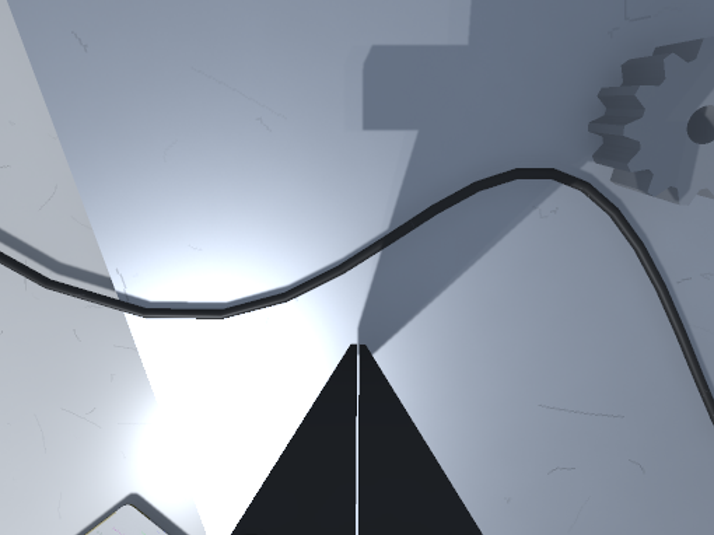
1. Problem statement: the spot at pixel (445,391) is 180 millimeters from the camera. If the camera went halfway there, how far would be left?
90 millimeters.
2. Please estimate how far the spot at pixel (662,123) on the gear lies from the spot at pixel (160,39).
142 millimeters.
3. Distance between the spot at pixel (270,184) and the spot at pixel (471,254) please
70 millimeters.
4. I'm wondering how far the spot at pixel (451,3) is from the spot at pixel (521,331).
108 millimeters.
